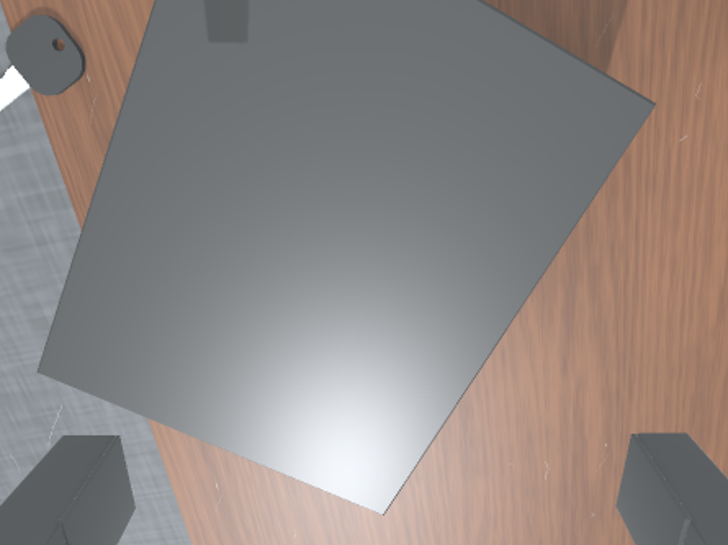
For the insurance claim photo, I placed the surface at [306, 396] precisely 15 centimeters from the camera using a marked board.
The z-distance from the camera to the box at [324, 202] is 13.3 centimeters.
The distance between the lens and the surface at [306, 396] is 15 centimeters.
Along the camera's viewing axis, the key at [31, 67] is 16 centimeters out.
